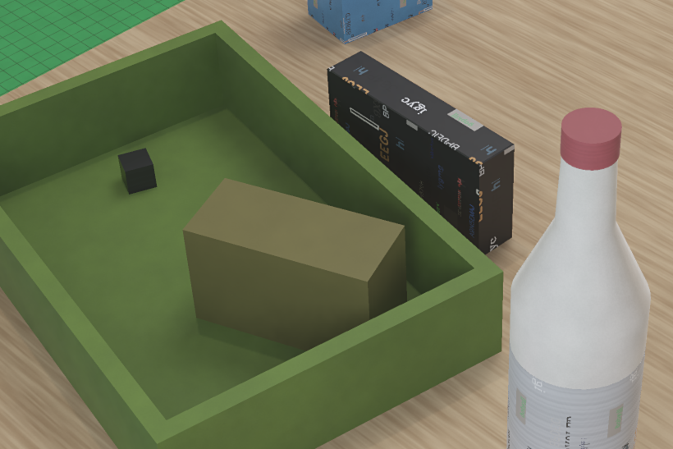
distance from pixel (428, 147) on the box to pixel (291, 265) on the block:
161 mm
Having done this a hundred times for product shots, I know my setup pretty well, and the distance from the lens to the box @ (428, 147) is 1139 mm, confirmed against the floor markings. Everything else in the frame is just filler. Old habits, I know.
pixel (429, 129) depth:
1133 mm
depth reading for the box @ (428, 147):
1139 mm
